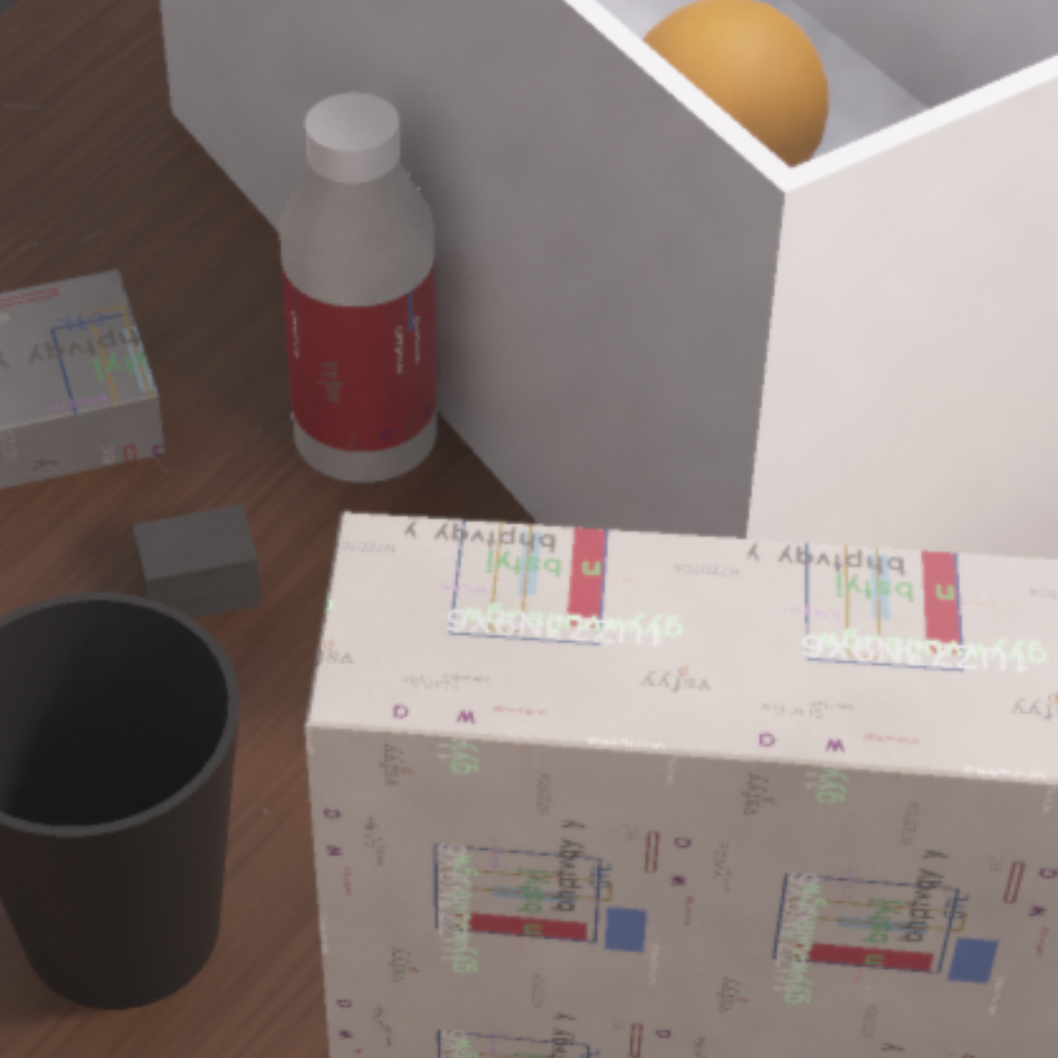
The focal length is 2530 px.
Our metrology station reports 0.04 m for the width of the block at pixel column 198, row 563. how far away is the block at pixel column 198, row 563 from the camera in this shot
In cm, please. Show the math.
True span ≈ 4.0 cm (given)
Endpoints: (140, 576), (254, 553)
Span in pixels = √((254 - 140)² + (576 - 553)²) = 116 px
Depth = focal length × true span / span in pixels = 2530 × 4.0 / 116 = 87.2 cm
